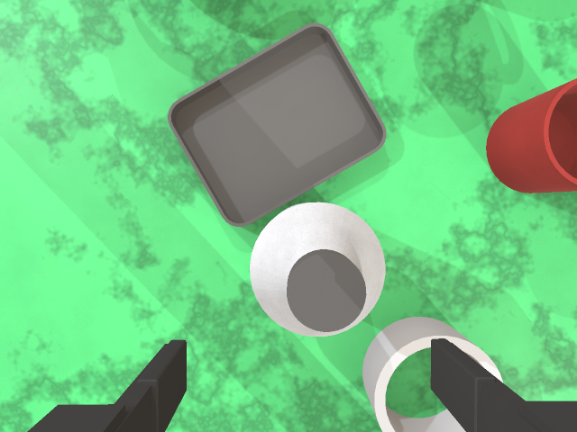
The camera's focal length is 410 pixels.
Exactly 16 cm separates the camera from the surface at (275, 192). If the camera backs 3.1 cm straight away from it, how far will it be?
19.1 cm
